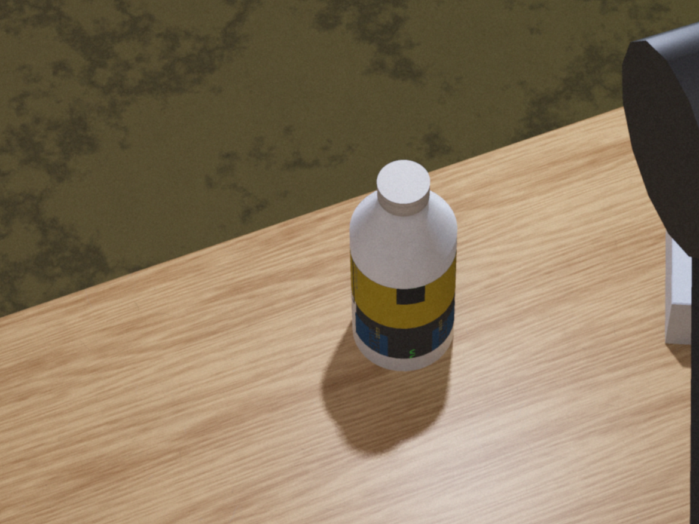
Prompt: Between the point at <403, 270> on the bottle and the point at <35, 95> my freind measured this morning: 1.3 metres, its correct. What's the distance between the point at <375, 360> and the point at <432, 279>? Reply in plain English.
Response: Measured point to point, the point at <375, 360> and the point at <432, 279> are 0.1 metres apart.

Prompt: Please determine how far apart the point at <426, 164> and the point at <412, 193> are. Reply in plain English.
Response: Going straight from the point at <426, 164> to the point at <412, 193> covers 1.2 metres.

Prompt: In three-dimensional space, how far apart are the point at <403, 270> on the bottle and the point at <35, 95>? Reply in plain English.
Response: Going straight from the point at <403, 270> on the bottle to the point at <35, 95> covers 1.3 metres.

